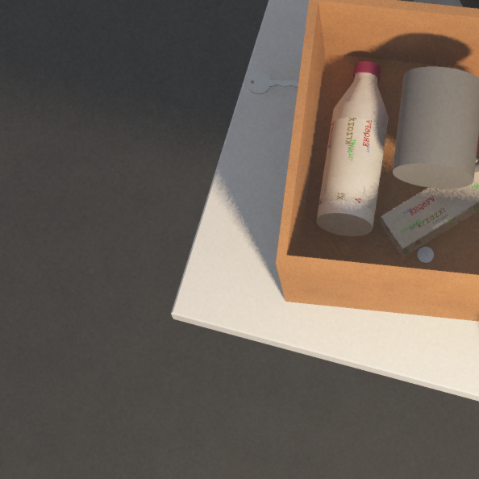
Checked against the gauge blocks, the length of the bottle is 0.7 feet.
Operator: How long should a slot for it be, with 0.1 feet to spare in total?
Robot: Going by the figure you gave, it's 0.8 feet.
